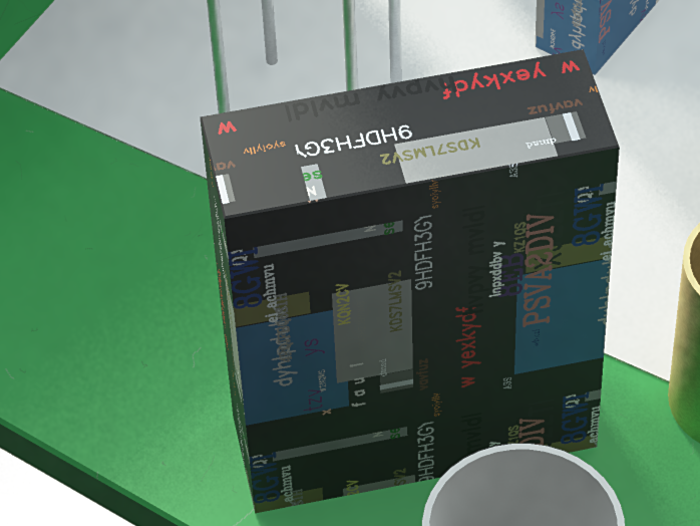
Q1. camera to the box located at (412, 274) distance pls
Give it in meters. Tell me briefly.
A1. Roughly 1.127m from the viewpoint.

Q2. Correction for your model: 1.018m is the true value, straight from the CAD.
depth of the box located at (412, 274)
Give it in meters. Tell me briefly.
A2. The camera is 1.018m from the box located at (412, 274).

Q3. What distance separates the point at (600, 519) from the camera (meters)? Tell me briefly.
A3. That's 1.03m.

